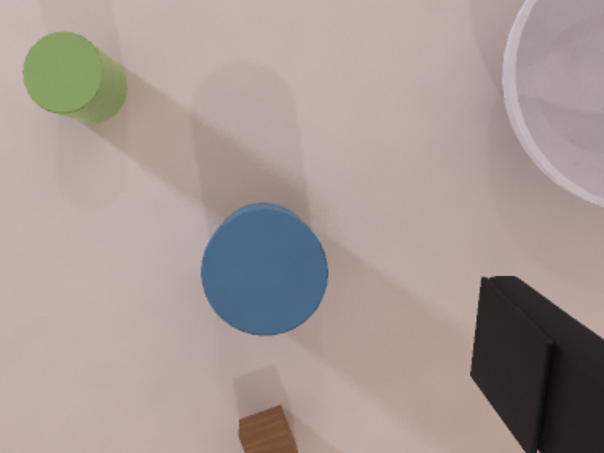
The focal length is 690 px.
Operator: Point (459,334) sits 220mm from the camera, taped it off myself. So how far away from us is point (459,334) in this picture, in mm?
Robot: 220
